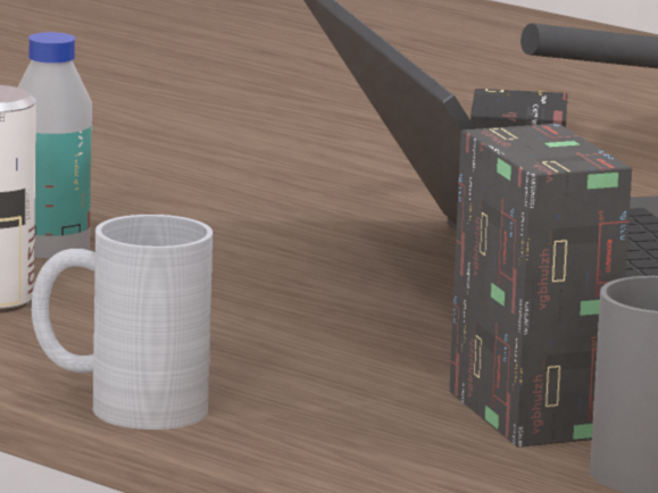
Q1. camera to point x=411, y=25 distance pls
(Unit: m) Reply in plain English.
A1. It's about 3.05 m away.

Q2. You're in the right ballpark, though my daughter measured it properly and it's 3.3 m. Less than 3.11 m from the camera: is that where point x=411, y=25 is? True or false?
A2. false

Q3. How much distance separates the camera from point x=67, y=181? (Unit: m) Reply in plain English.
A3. Depth: 2.57 m.

